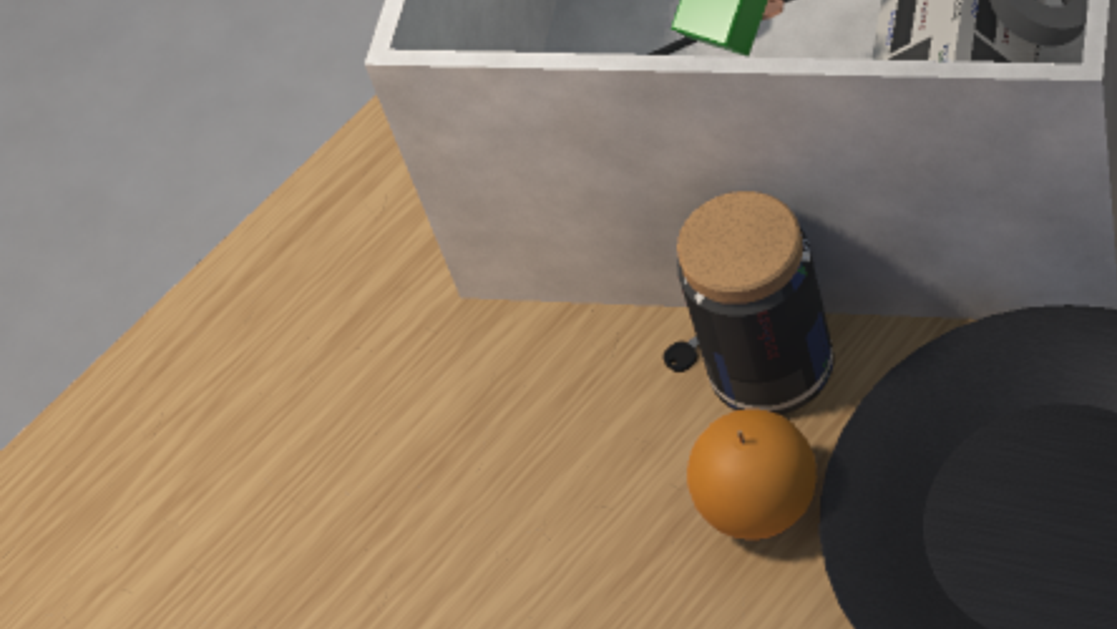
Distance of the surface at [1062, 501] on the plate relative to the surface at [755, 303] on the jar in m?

The distance is about 0.2 m.

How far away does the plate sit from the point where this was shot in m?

It's about 1.41 m away.

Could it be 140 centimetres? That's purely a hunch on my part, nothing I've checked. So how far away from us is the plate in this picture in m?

1.41 m from the camera.

